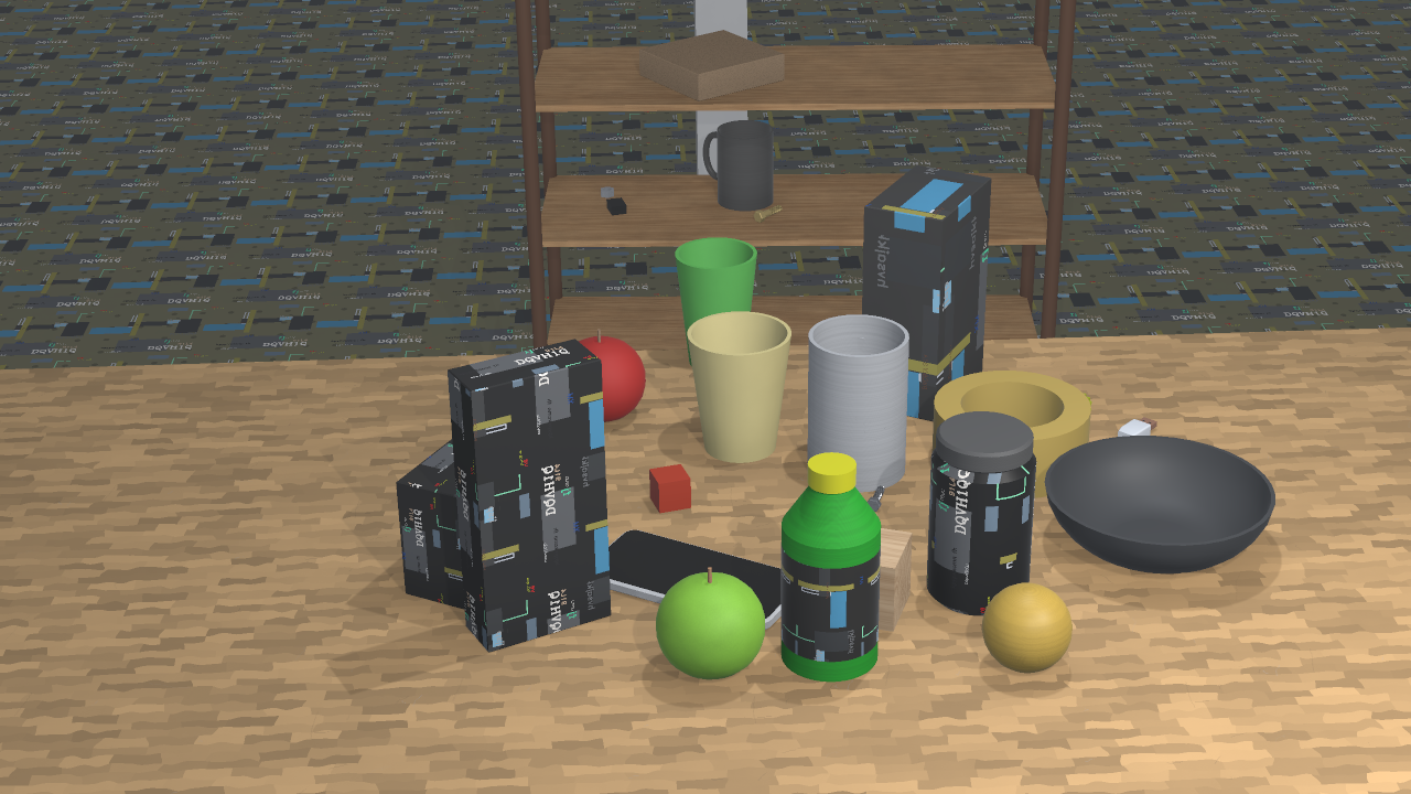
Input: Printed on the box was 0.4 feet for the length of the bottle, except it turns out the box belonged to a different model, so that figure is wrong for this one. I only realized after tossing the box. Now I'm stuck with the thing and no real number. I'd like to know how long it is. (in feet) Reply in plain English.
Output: It's 0.5 feet long.
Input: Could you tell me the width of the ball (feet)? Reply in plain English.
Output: Probably around 0.2 feet.
